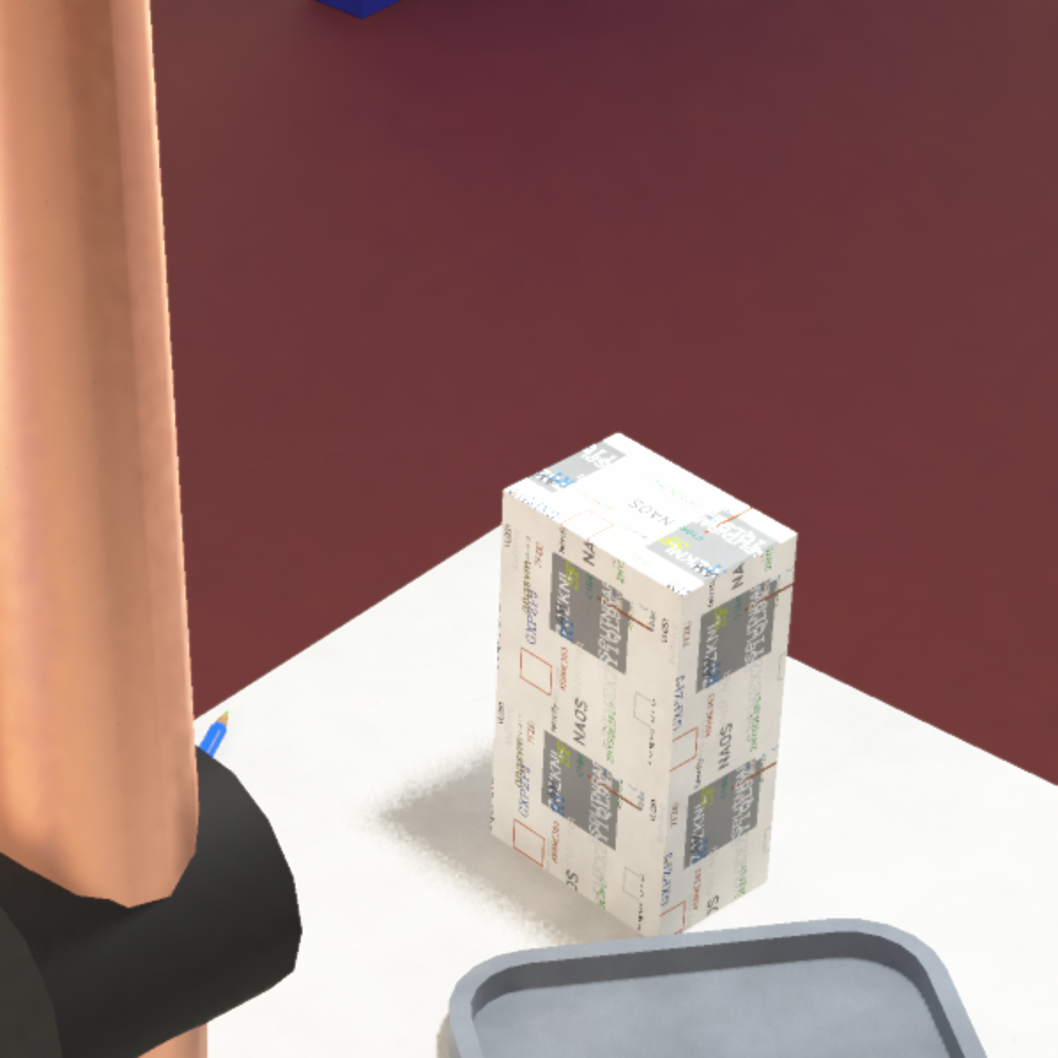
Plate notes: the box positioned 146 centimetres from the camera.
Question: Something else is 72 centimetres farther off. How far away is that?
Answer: 218 centimetres.

